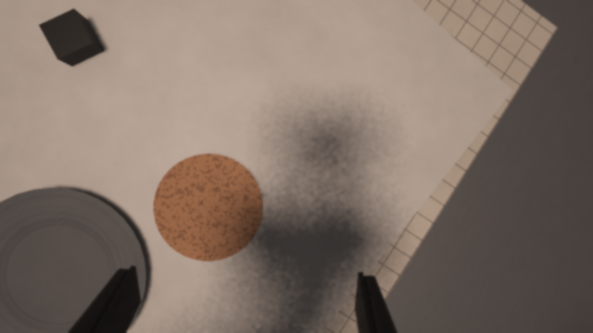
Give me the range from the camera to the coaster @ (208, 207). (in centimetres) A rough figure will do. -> 39
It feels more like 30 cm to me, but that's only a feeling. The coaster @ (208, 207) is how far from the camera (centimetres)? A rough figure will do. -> 39
